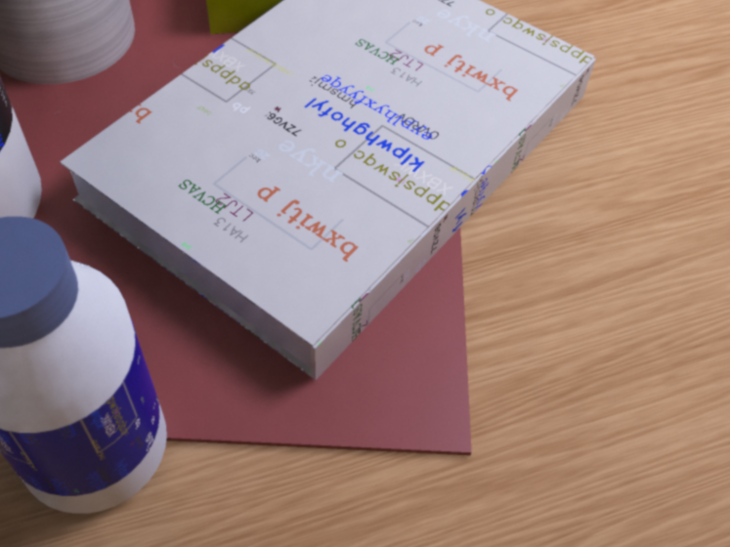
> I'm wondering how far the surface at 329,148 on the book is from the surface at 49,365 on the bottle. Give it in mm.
155 mm
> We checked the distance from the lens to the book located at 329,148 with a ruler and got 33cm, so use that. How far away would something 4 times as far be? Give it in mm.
1320 mm
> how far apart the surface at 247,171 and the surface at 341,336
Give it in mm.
75 mm
